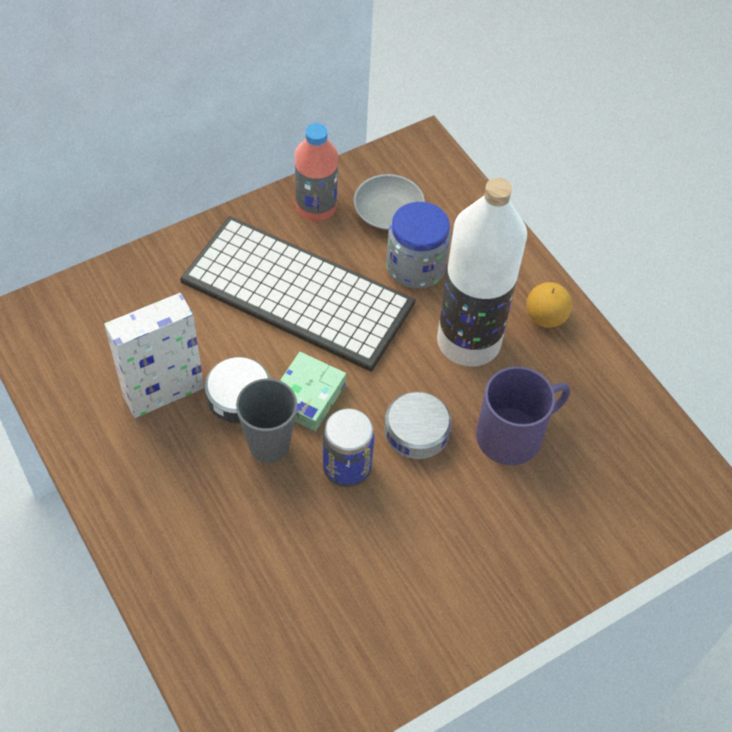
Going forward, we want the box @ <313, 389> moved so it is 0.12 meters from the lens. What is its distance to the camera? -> 1.54 meters
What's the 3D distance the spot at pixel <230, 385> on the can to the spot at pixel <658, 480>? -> 0.56 meters
